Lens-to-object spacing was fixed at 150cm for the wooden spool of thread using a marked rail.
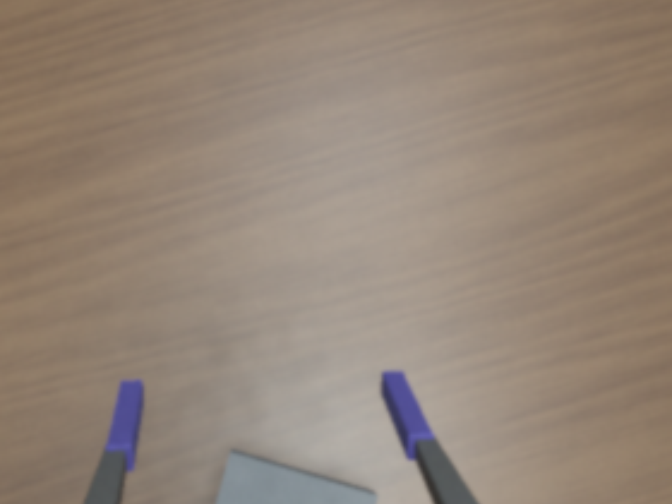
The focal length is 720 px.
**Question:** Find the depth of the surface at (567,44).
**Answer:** I'd say 41.2cm.

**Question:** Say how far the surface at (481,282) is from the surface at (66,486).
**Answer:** Around 23.7cm, point to point.

